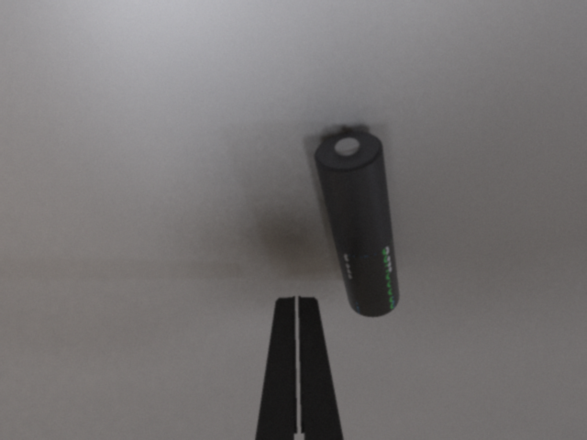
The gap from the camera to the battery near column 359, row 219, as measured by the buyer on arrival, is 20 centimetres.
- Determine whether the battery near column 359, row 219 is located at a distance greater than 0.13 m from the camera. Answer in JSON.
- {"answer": true}
